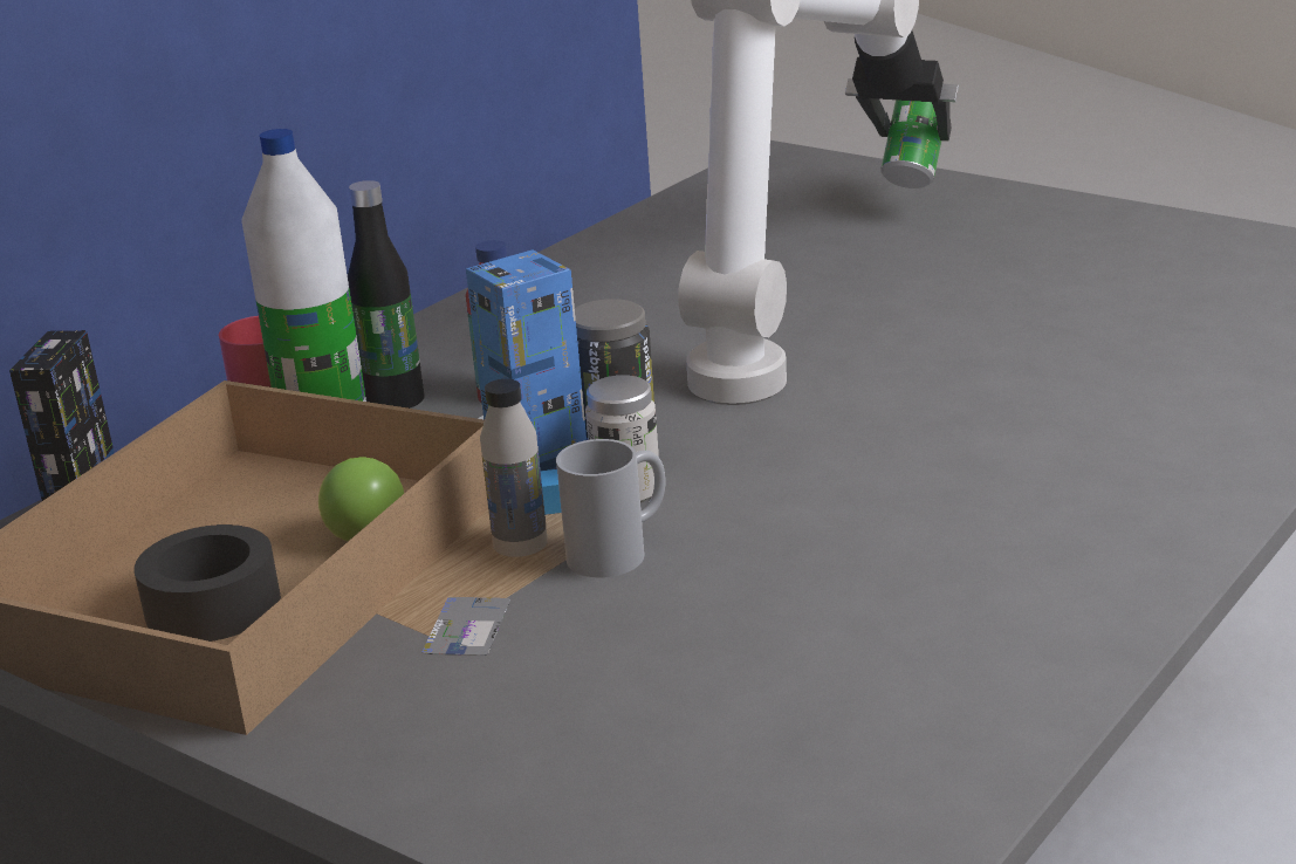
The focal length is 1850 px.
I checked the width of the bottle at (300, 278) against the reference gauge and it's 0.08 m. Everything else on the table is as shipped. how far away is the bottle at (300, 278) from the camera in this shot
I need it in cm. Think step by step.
Physical size ≈ 8.0 cm (given)
Endpoints: (252, 275), (345, 261)
Size in pixels = √((345 − 252)² + (275 − 261)²) = 94 px
Distance = focal length × physical size / size in pixels = 1850 × 8.0 / 94 = 157.4 cm
